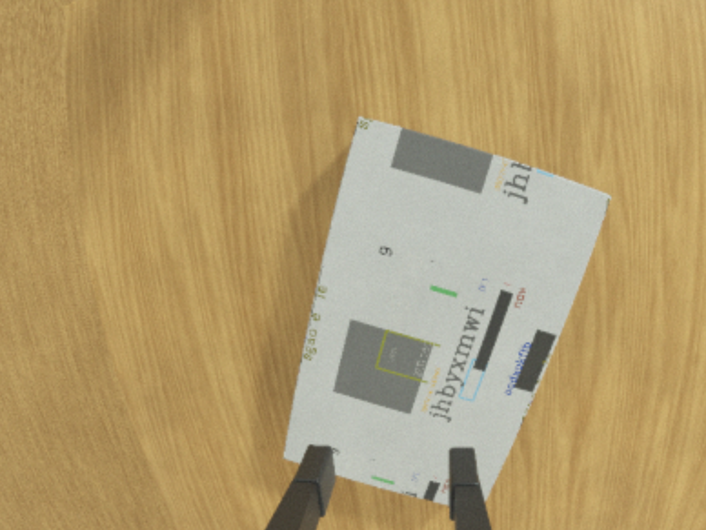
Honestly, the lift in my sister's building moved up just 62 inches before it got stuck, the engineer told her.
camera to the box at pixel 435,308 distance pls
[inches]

Roughly 9.8 inches.

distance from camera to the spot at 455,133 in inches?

Roughly 10.3 inches.

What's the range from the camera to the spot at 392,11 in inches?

Roughly 9.9 inches.

